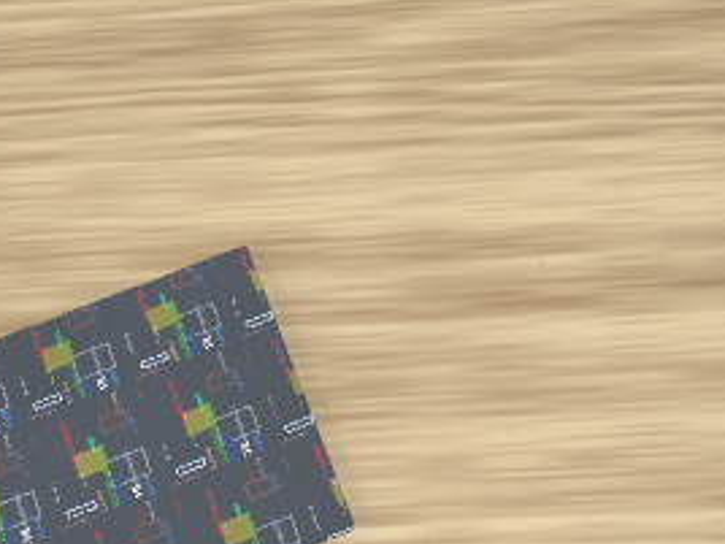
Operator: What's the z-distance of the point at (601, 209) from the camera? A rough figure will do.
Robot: 16 in.
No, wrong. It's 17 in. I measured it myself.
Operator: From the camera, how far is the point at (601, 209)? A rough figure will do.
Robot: 17 in.
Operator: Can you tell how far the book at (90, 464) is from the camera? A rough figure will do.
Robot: 15 in.
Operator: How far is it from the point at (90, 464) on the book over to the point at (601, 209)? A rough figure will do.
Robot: 11 in.
